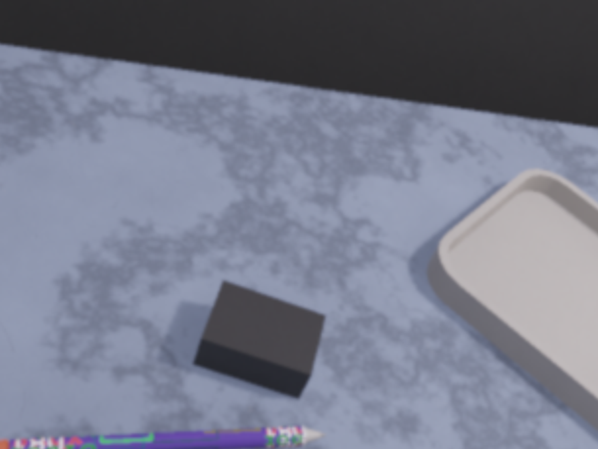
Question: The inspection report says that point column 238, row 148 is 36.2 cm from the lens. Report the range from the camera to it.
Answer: 36.2 cm

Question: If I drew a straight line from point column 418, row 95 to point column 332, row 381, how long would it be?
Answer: 49.2 cm

